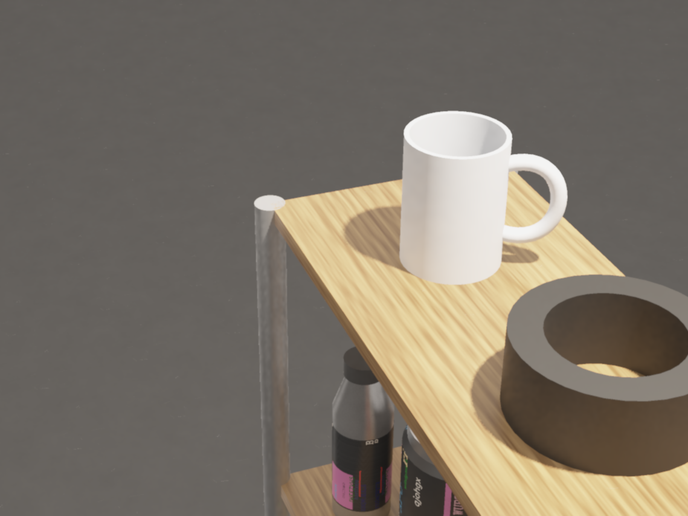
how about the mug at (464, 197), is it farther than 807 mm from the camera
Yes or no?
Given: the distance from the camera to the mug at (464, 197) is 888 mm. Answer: yes
